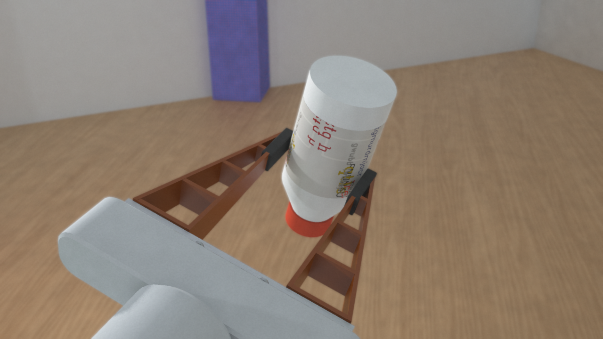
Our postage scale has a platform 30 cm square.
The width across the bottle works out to 4.6 cm.
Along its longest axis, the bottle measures 11.5 cm.
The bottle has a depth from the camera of 31.7 cm.
